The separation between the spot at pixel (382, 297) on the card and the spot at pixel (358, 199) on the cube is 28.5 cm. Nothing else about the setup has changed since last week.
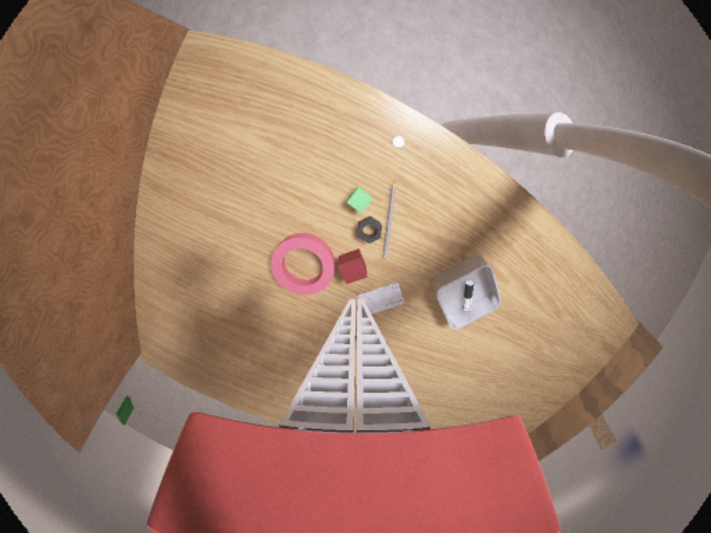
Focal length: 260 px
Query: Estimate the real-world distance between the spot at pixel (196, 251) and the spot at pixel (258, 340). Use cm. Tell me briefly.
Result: 34 cm
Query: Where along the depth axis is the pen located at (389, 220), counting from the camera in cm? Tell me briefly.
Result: The camera is 59.2 cm from the pen located at (389, 220).
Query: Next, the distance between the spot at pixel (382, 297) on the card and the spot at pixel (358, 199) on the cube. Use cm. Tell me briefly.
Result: It's 28.5 cm, as stated.
